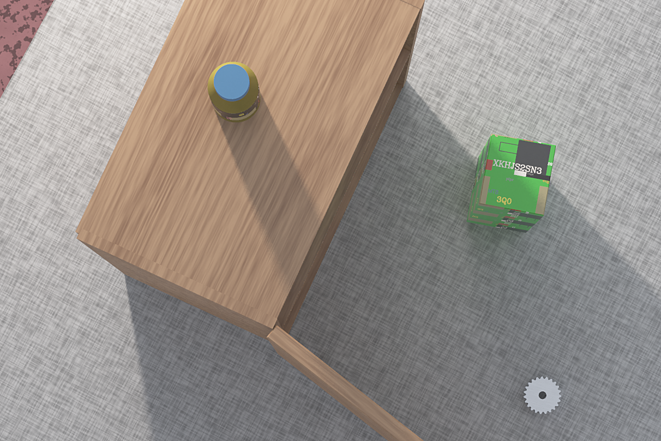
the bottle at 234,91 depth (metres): 1.87
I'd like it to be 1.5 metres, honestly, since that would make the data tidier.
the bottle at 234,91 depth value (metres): 1.87
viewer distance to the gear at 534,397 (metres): 2.39
